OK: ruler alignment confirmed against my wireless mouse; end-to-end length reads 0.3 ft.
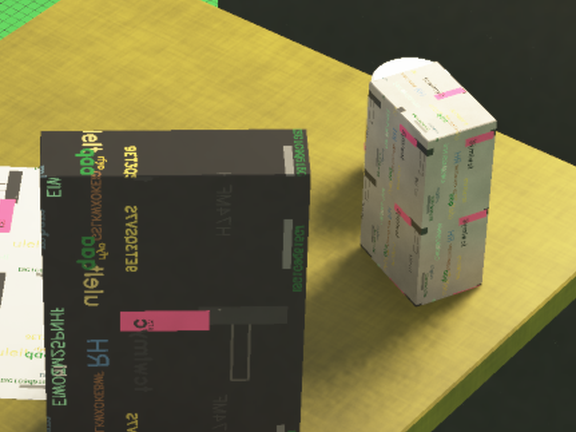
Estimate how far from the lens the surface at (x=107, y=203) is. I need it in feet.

Approximately 6.6 ft.

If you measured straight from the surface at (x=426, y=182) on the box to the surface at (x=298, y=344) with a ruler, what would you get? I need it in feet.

Just about 0.7 ft.

